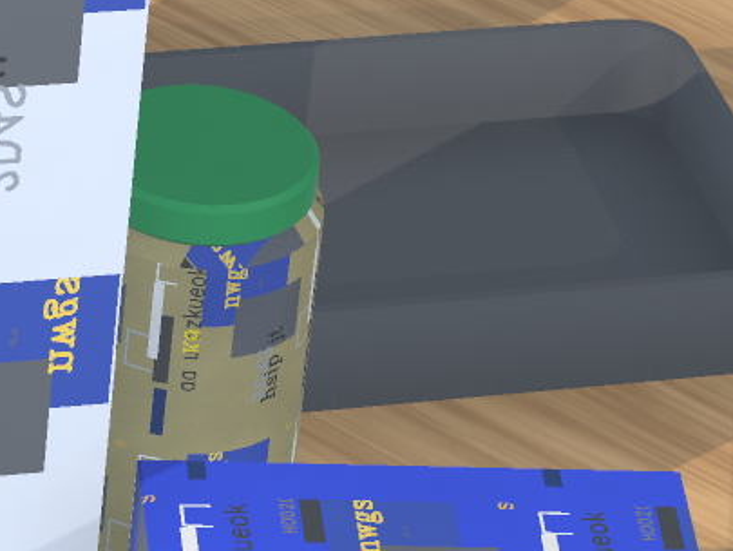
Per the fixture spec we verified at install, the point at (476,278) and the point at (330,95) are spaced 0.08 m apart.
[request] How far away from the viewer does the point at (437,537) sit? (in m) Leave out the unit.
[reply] 1.46
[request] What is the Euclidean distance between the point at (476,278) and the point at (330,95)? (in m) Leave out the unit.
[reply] 0.08
